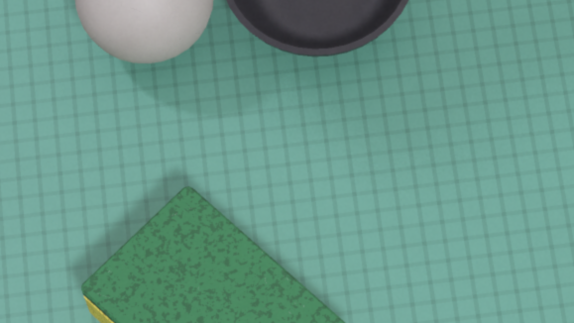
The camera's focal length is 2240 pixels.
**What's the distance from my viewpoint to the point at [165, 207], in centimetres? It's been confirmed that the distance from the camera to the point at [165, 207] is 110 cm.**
110 cm

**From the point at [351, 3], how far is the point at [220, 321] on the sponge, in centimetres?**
19.9 cm

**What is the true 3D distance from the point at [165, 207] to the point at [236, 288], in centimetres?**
5.6 cm

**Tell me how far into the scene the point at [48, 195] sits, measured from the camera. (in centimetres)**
114.1 cm

